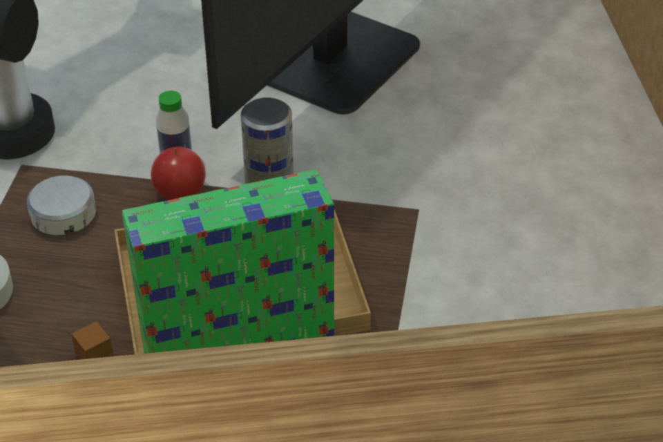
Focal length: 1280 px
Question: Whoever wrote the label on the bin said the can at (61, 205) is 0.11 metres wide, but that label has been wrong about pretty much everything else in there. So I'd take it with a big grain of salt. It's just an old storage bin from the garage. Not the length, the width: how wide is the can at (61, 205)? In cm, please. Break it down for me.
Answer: Distance ≈ 163.5 cm
Edges: (29, 212), (94, 199)
Apparent size = √((94 - 29)² + (212 - 199)²) = 66 px
Physical size = distance · apparent size / focal length = 163.5 · 66 / 1280 = 8.4 cm
